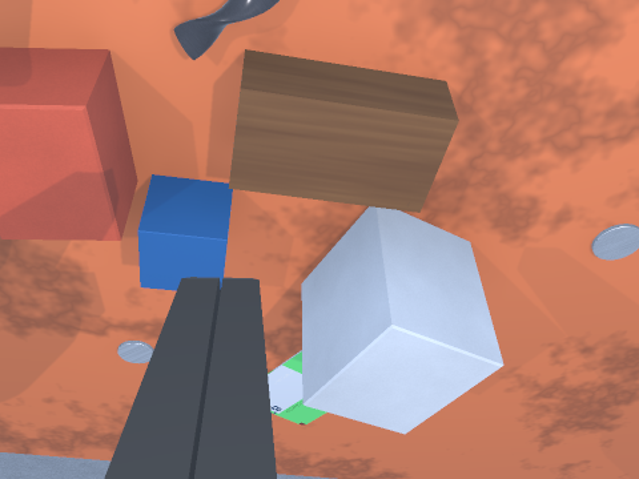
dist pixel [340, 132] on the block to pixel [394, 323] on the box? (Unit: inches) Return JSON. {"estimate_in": 2.6}
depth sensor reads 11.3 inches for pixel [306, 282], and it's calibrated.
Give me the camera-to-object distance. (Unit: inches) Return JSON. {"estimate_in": 11.3}
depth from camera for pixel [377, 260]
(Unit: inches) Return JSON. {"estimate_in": 9.3}
